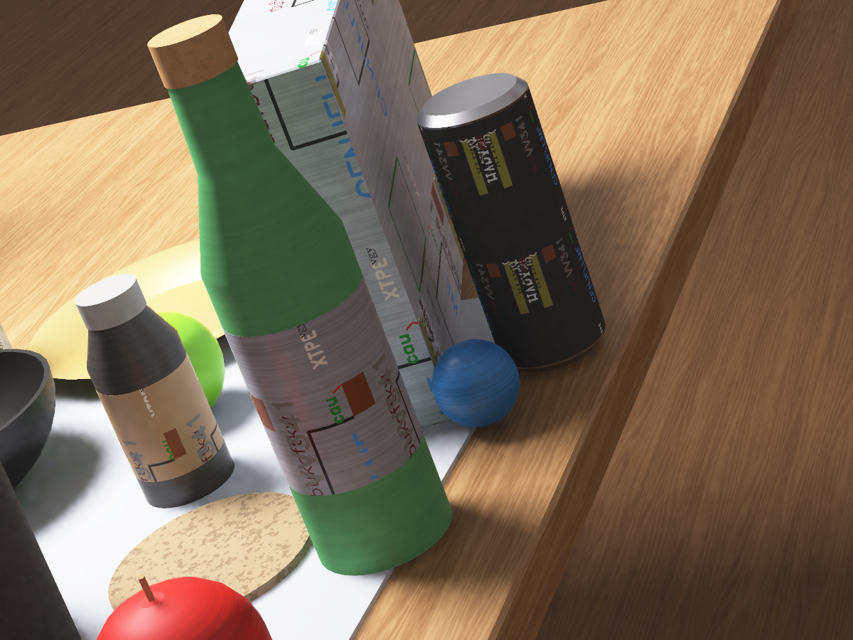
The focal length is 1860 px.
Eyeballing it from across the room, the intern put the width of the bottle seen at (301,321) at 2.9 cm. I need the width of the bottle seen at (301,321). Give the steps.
Distance ≈ 73.0 cm
Edges: (220, 323), (358, 265)
Apparent span = √((358 - 220)² + (323 - 265)²) = 150 px
Actual span = distance × apparent span / focal length = 73.0 × 150 / 1860 = 5.9 cm
